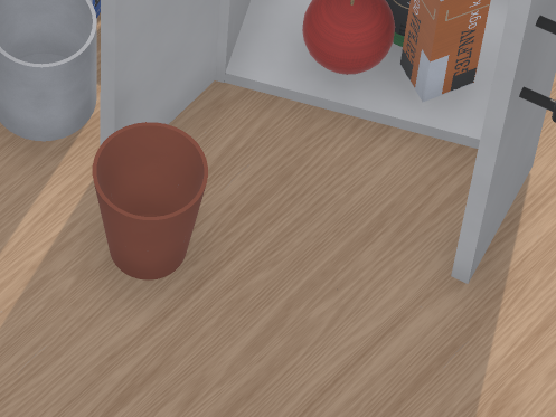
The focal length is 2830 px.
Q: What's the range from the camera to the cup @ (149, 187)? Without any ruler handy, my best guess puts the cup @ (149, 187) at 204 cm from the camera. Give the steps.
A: True size ≈ 7.7 cm
Edges: (94, 185), (197, 214)
Apparent size = √((197 − 94)² + (214 − 185)²) = 107 px
Distance = focal length × true size ÷ apparent size = 2830 × 7.7 ÷ 107 = 203.7 cm
